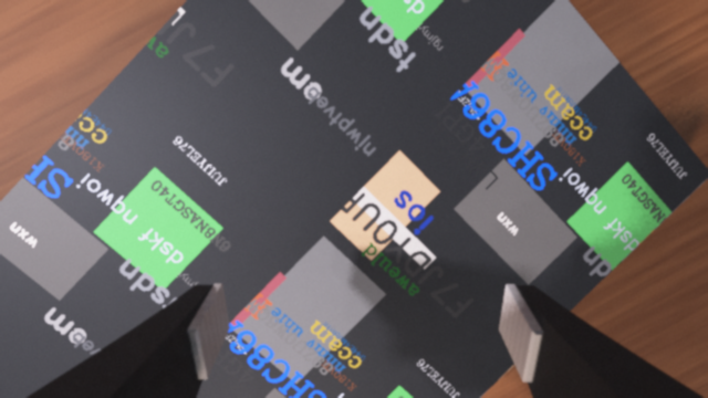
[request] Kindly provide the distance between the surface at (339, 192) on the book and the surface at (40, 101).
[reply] About 10.4 cm
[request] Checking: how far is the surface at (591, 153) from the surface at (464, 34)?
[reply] About 5.8 cm
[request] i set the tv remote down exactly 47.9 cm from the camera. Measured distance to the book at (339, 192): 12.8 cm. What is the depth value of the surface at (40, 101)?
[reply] About 13.1 cm
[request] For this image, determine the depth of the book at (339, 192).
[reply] 12.8 cm
